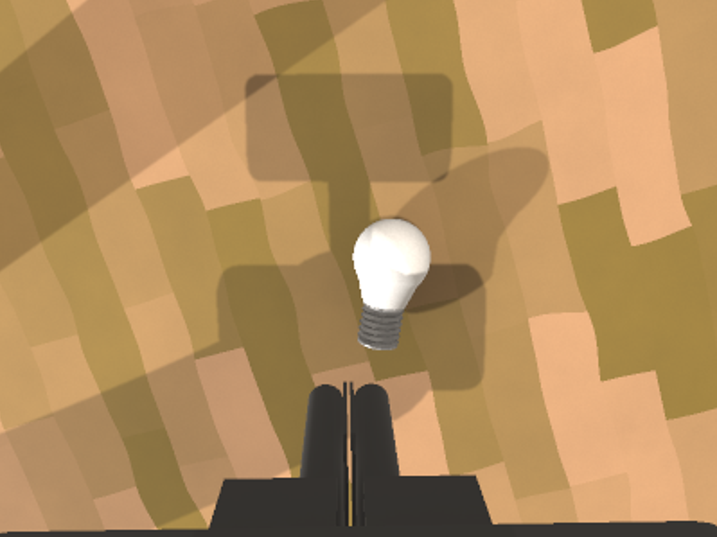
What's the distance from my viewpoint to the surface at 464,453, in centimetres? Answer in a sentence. The depth of the surface at 464,453 is 33.5 centimetres.
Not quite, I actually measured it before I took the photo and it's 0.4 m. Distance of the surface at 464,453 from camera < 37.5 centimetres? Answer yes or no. No.
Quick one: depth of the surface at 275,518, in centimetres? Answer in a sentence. The surface at 275,518 sits 12.9 centimetres from the camera.
